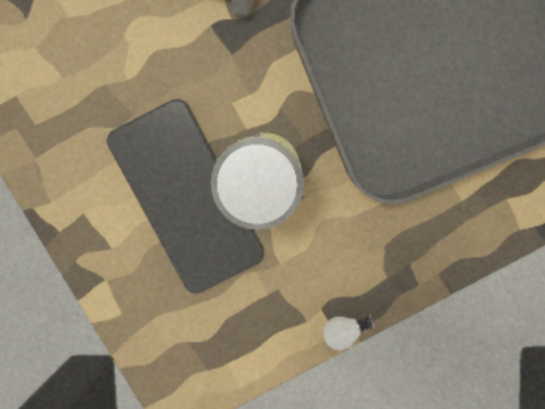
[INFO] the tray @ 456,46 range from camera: 0.479 meters.
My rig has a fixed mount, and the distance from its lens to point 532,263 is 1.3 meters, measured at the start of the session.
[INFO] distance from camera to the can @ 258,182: 0.36 meters.
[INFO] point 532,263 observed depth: 1.3 meters.
